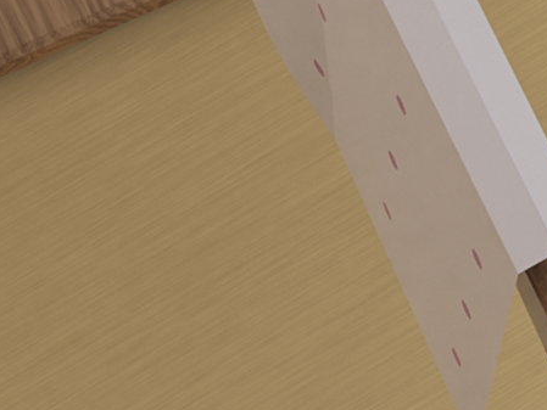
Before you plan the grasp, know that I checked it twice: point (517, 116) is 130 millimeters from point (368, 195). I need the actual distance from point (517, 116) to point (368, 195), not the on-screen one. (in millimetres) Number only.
130
